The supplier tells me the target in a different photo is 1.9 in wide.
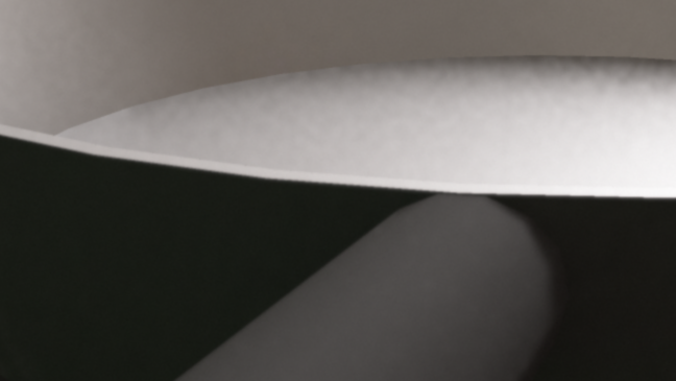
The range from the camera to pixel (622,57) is 19.2 in.
